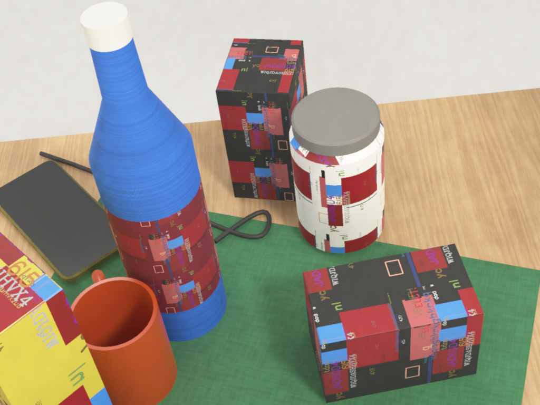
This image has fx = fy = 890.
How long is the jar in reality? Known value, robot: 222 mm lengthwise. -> 222 mm.
